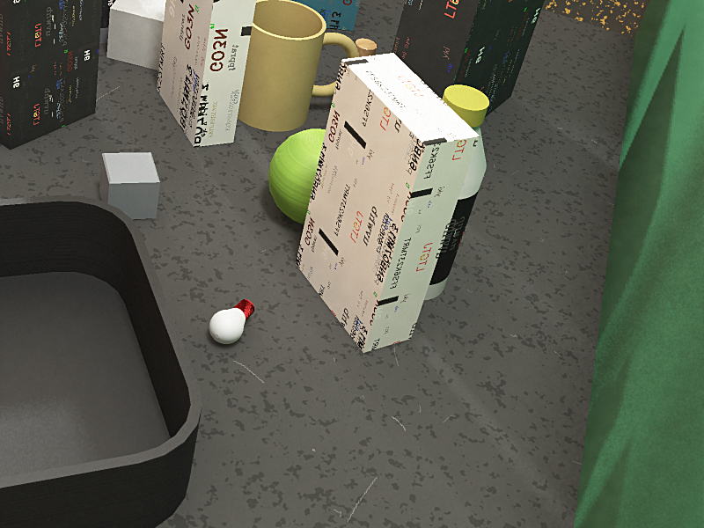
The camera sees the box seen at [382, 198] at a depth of 25.7 inches.
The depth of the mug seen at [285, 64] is 33.5 inches.
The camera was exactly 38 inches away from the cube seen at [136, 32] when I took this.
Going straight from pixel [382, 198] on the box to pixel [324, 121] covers 11.9 inches.
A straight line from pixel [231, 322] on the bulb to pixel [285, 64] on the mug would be 11 inches long.
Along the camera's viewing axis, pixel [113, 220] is 28.2 inches out.
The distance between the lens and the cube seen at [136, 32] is 38 inches.
